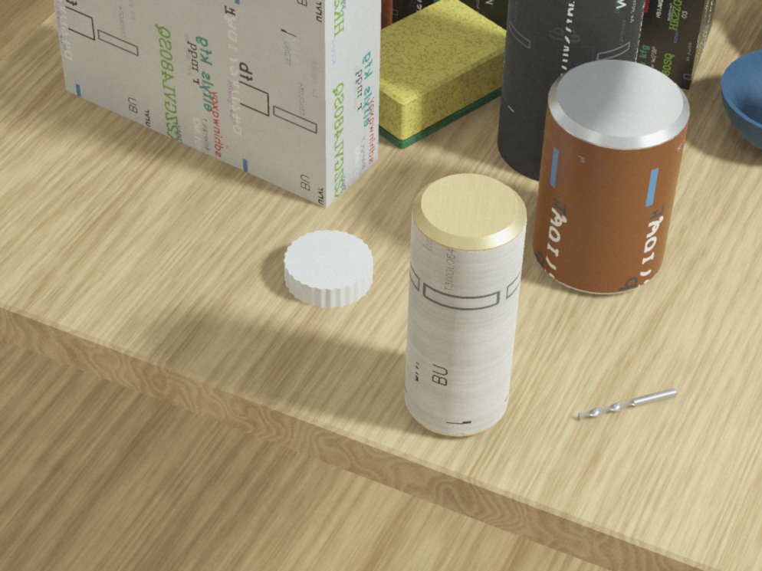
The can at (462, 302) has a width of 2 inches.
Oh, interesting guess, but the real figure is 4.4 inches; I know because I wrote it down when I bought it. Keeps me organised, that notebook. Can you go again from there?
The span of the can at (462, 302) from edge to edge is 4.4 inches.
